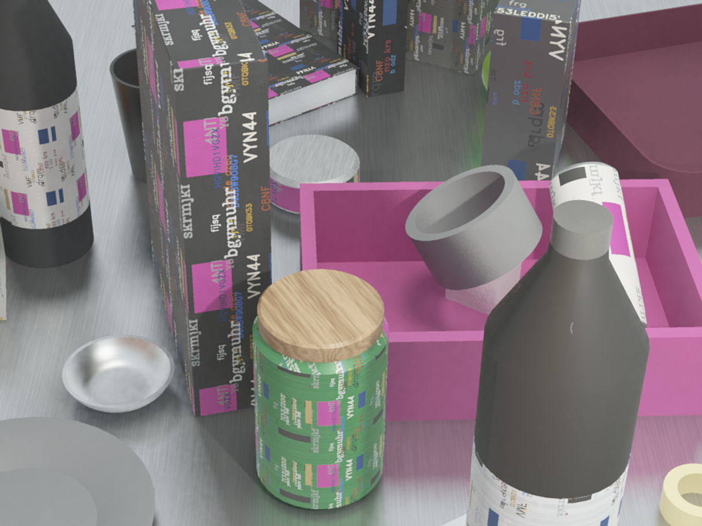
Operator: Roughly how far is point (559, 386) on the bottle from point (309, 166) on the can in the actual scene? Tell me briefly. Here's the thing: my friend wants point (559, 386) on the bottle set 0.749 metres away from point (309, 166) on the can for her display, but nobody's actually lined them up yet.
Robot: Close to 0.561 metres.
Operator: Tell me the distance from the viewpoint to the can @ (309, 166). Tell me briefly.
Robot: Its depth is about 1.266 metres.
